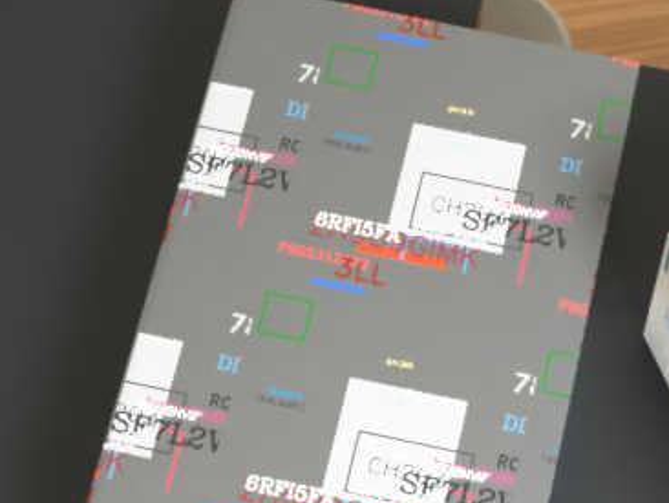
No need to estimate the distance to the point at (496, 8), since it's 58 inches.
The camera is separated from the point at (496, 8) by 58 inches.
